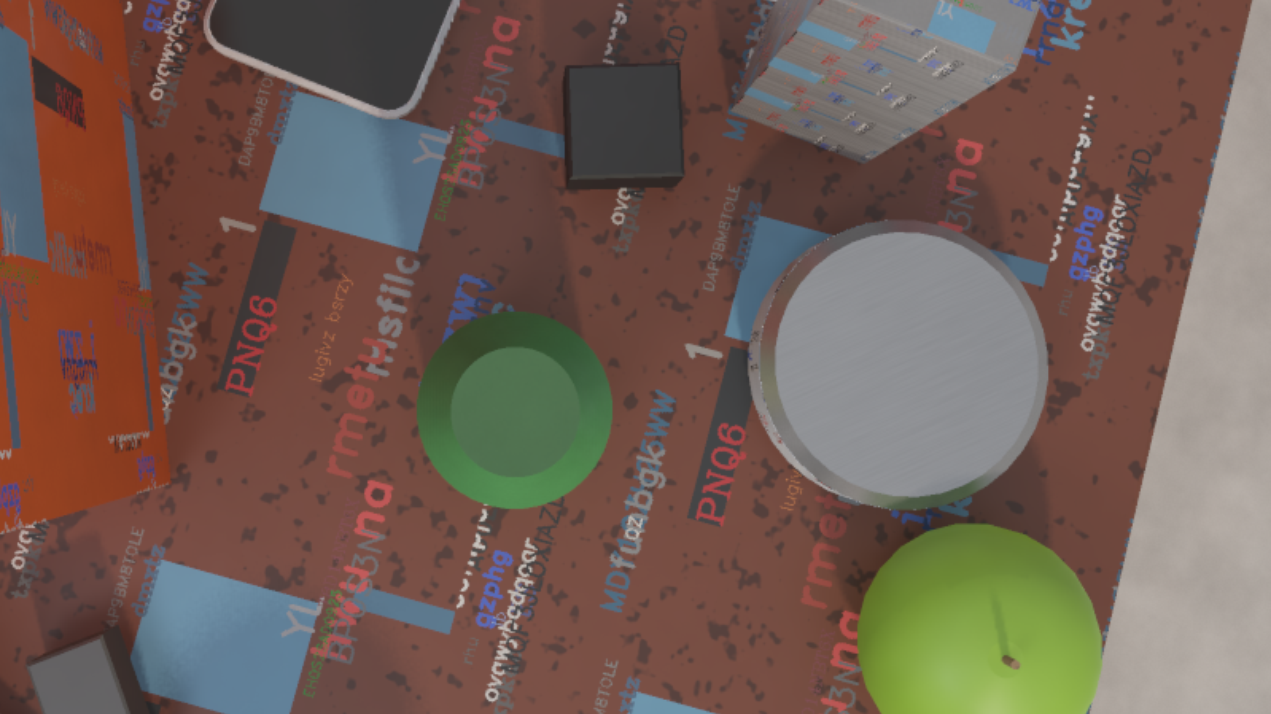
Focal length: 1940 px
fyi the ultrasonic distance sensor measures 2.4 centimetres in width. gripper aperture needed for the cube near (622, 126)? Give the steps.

Depth ≈ 57.6 cm
Opposite edges: (563, 127), (681, 124)
Apparent size = sqrt((681 - 563)^2 + (127 - 124)^2) = 118 px
Real size = depth * apparent size / focal length = 57.6 * 118 / 1940 = 3.5 cm
